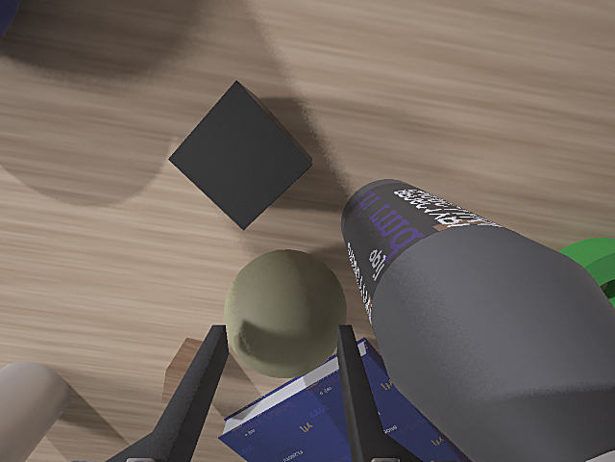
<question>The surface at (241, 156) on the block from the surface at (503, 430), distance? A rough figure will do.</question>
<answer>11 cm</answer>
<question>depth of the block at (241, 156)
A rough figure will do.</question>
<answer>11 cm</answer>
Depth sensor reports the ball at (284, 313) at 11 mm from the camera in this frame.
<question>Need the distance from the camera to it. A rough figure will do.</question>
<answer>Roughly 11 cm. The 11 mm figure must have the wrong number or unit.</answer>
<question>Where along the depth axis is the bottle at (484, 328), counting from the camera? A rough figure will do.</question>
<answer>5 cm</answer>
